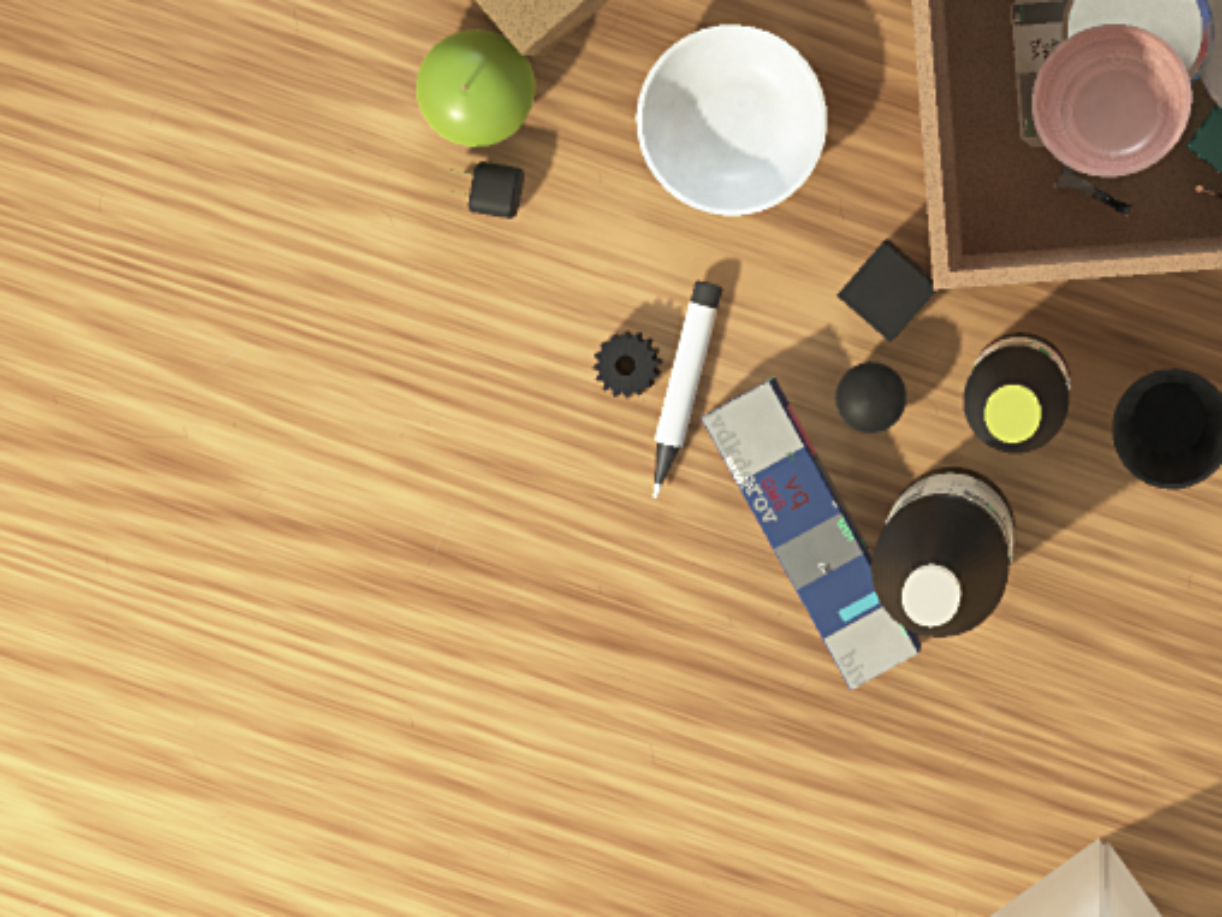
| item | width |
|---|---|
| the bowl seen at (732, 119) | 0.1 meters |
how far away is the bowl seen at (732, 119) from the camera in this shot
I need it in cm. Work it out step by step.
Physical size ≈ 10.0 cm (as stated)
Edge pixels: (638, 119), (826, 119)
Size in the image = 826 - 638 = 188 px
Focal length ≈ 3560 px
Depth = focal length * physical size / size in the image = 3560 * 10.0 / 188 = 189.4 cm
